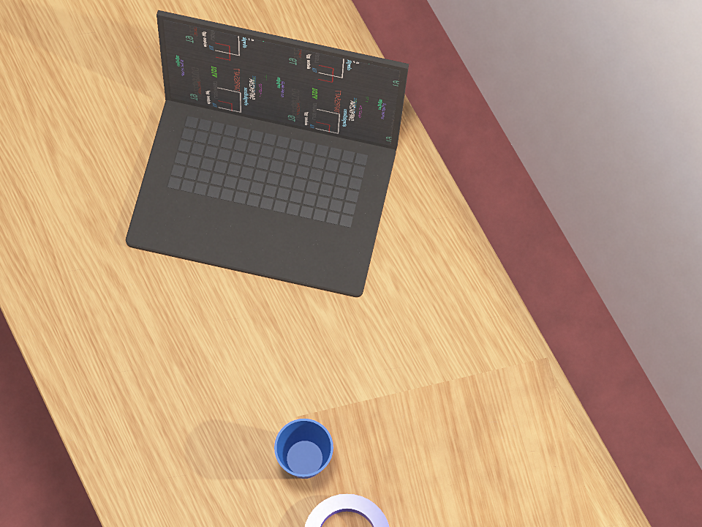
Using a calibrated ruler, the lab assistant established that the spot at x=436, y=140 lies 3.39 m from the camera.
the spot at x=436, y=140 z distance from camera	3.39 m
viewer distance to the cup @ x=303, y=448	2.37 m
